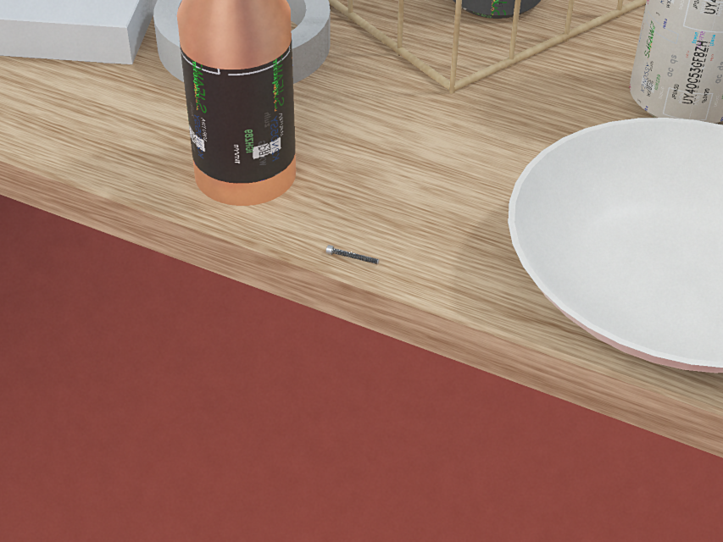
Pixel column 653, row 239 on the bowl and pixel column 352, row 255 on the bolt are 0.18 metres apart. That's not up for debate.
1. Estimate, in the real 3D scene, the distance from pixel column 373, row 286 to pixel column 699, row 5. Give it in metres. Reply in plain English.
The straight-line distance between pixel column 373, row 286 and pixel column 699, row 5 is 0.267 m.
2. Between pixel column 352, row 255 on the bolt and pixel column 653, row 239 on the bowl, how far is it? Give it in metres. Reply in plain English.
The 3D distance between pixel column 653, row 239 on the bowl and pixel column 352, row 255 on the bolt comes to 0.18 m.
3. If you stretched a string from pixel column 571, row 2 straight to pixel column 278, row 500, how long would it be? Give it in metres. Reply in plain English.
Going straight from pixel column 571, row 2 to pixel column 278, row 500 covers 0.9 m.
